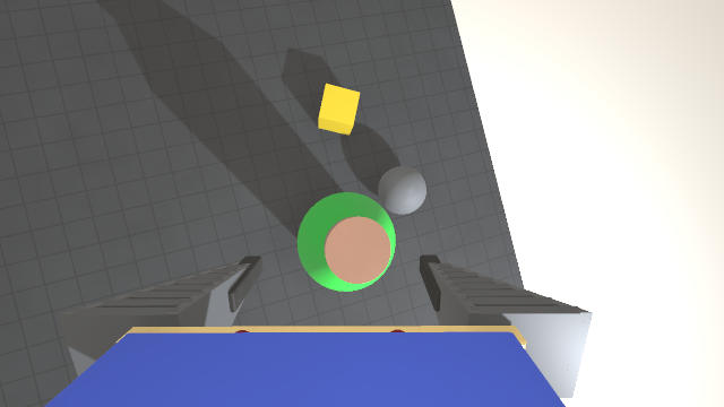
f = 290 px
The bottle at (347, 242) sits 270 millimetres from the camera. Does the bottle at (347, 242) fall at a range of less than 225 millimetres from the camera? No
